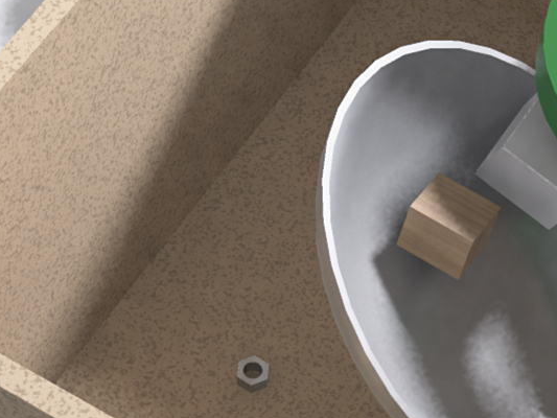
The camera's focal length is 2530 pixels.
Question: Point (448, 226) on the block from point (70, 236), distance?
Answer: 159mm

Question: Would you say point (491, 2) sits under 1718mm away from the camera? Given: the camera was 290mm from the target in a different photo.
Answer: Yes

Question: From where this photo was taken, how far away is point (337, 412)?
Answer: 1063mm

